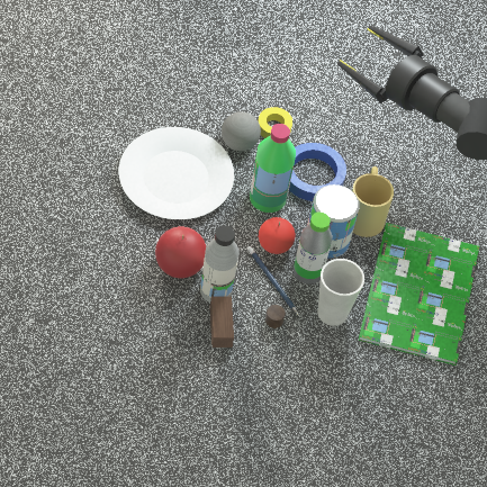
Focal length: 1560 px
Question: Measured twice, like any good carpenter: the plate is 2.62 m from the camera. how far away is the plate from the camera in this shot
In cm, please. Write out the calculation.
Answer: Distance from the camera = 262.0 cm (as stated)
No estimate is needed, so the answer is 262.0 cm.
